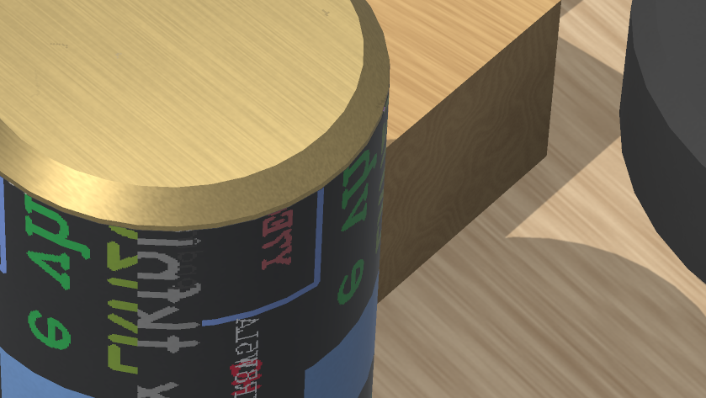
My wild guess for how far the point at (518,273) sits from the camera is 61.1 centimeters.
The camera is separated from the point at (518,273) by 79.5 centimeters.
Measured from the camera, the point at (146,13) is 66.3 centimeters away.
